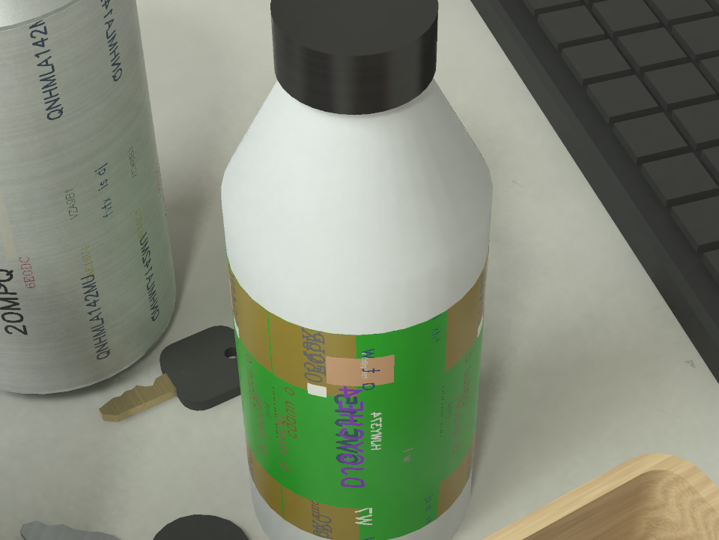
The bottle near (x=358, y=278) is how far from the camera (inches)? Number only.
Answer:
10.8
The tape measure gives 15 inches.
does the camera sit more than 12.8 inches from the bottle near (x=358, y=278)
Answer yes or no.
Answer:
yes
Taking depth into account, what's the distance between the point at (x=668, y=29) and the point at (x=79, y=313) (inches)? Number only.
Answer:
11.9
